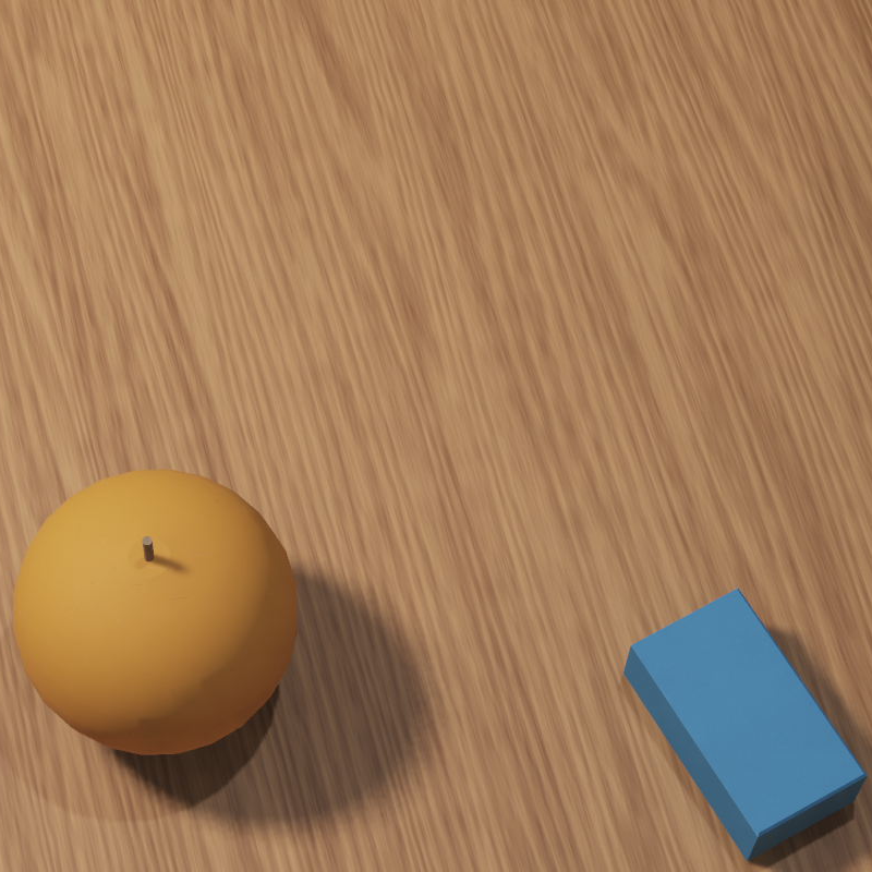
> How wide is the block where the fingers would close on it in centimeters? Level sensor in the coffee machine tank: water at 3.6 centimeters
3.8 centimeters
